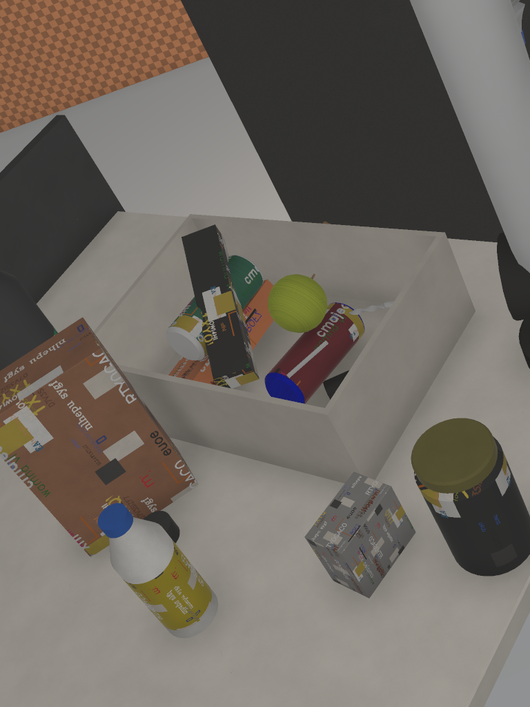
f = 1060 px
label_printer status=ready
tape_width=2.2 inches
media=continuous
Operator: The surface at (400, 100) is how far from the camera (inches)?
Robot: 65.9 inches
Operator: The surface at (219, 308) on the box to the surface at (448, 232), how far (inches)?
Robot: 30.2 inches
